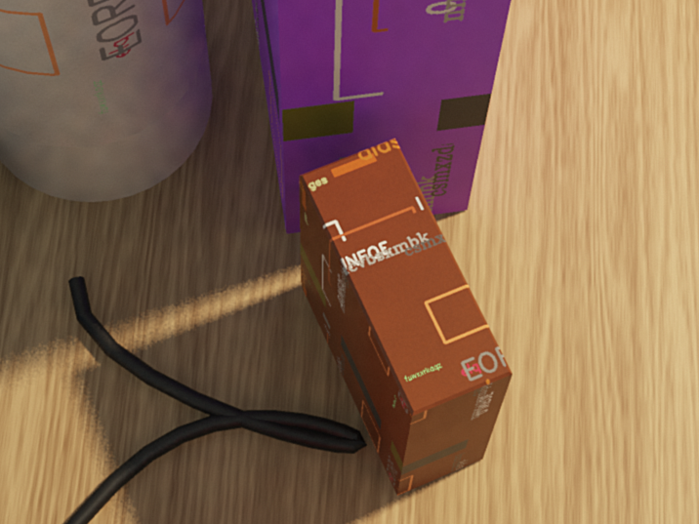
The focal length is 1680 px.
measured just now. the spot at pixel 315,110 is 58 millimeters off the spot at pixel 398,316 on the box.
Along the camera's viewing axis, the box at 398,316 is 399 millimeters out.
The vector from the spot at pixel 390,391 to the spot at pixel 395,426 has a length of 16 millimeters.
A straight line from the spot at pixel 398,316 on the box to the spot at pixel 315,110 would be 58 millimeters long.
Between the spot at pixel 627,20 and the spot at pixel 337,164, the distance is 146 millimeters.
